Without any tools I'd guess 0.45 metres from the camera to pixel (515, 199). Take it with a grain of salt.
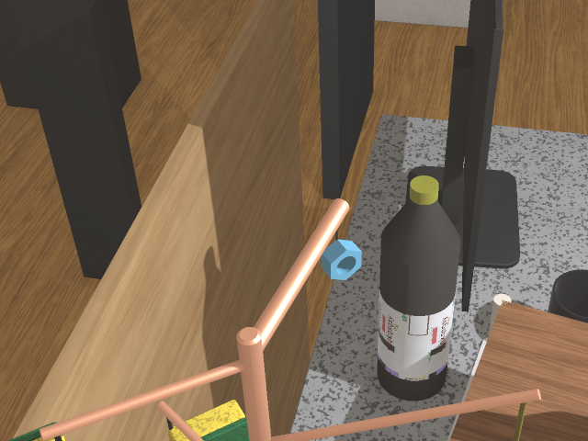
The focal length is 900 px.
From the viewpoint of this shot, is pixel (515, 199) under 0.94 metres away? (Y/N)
N
